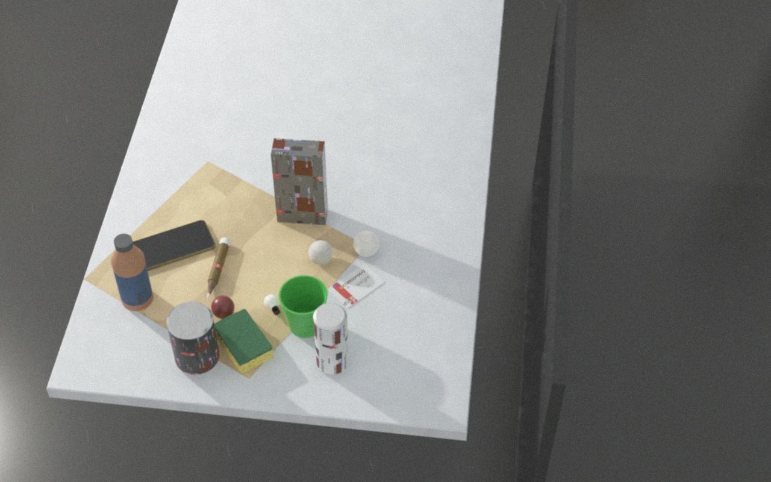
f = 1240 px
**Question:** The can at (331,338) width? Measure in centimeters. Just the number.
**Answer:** 5

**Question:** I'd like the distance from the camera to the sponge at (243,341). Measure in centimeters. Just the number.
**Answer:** 205

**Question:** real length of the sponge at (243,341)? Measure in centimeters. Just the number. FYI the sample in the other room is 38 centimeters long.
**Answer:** 10

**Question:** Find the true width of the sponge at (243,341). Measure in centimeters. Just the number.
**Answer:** 7

